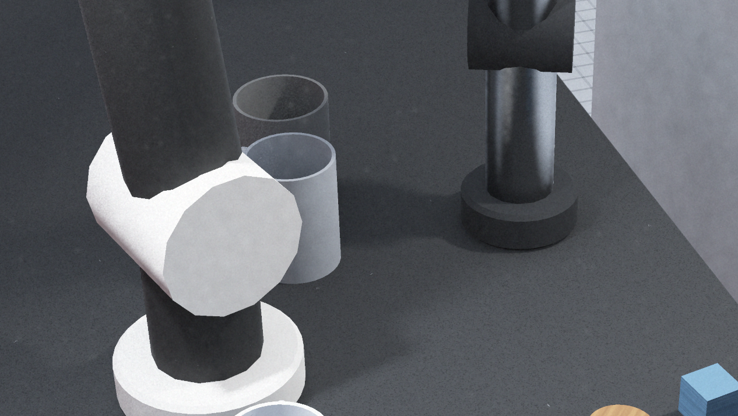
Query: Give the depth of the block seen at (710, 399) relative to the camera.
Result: Depth: 1.176 m.
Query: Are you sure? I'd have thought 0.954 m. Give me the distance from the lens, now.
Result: It's 1.176 m away.
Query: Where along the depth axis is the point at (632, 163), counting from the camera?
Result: Somewhere near 2.297 m.
